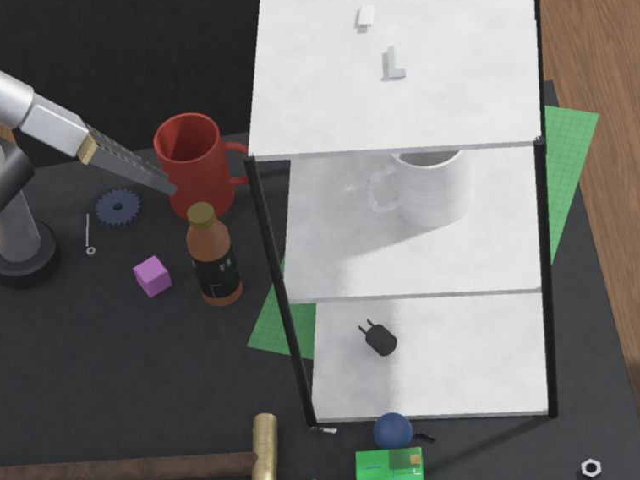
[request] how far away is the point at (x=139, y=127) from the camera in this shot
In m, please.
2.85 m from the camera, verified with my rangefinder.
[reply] 2.85 m
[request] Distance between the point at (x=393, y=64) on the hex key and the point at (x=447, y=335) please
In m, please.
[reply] 0.46 m
